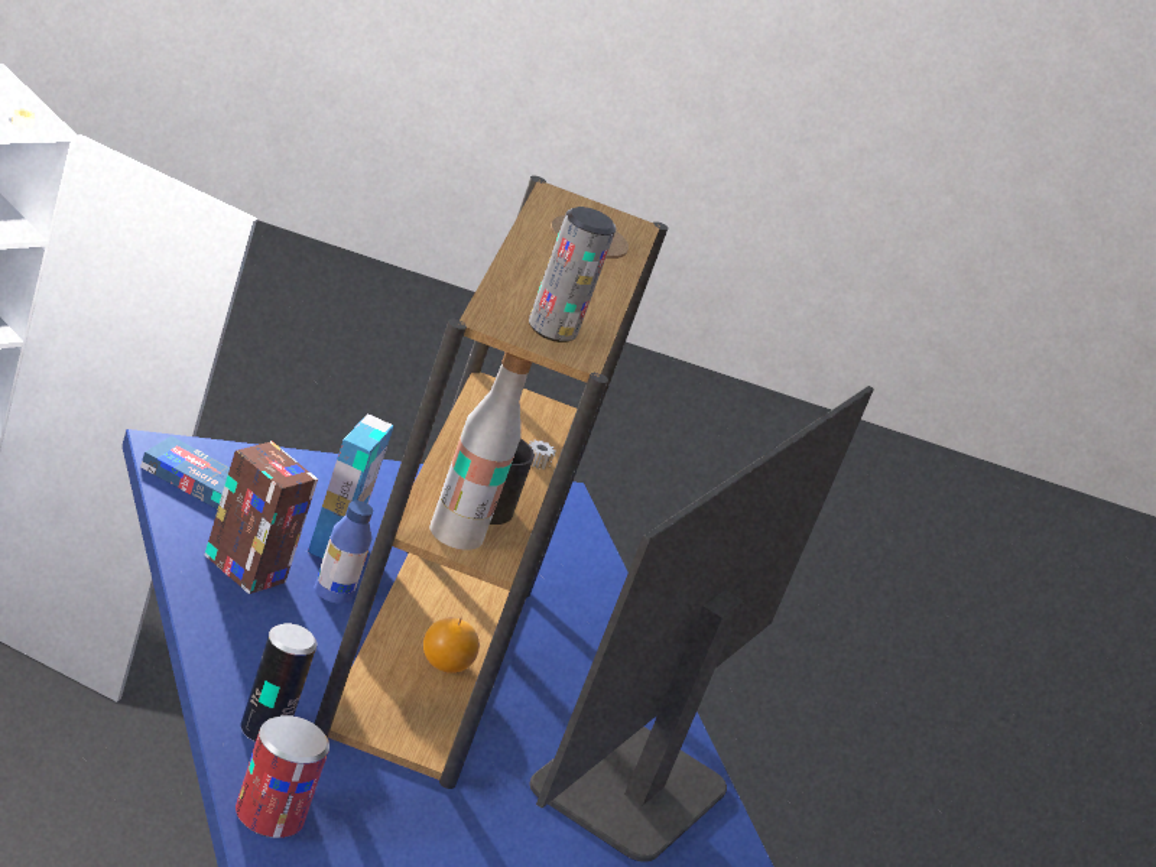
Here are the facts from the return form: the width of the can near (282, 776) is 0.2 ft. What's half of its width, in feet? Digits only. 0.1
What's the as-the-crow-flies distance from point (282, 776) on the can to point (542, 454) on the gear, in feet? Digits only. 1.5
